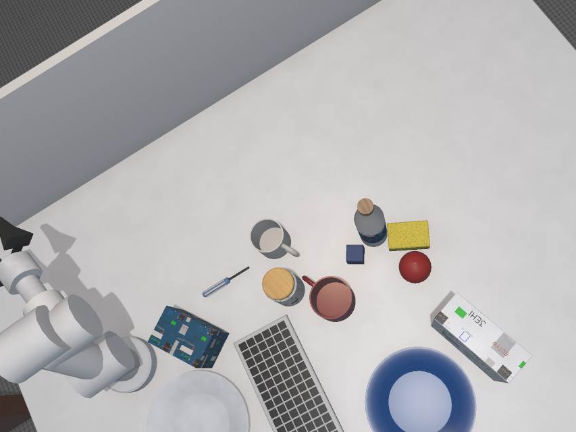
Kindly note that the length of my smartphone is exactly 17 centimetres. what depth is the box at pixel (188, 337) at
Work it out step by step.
Real span: about 14.5 cm
Opposite edges: (157, 322), (218, 353)
Span in the image = sqrt((218 - 157)^2 + (353 - 322)^2) = 68 px
Focal length: about 590 px
Distance from the camera = focal length * real span / span in the image = 590 * 14.5 / 68 = 125.8 cm
